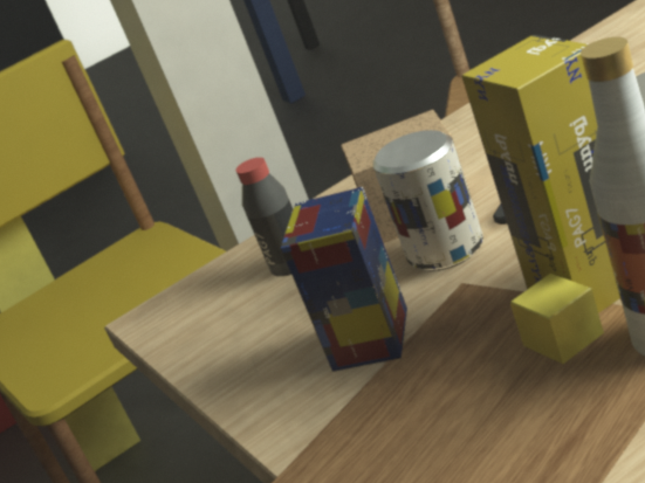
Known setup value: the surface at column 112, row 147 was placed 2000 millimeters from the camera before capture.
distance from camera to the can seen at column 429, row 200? 947 millimeters
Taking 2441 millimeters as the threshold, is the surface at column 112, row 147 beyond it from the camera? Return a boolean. False
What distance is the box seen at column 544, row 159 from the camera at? 783 millimeters
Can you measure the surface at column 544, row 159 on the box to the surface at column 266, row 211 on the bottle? 336 millimeters
